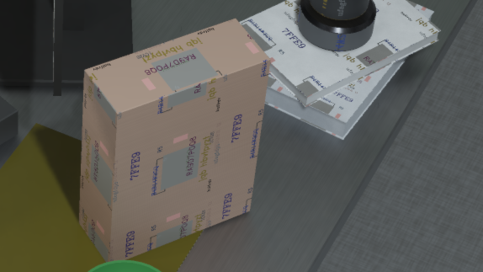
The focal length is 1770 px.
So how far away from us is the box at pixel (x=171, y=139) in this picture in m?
1.68 m
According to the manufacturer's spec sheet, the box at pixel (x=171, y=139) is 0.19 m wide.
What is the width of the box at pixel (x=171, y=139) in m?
0.19 m
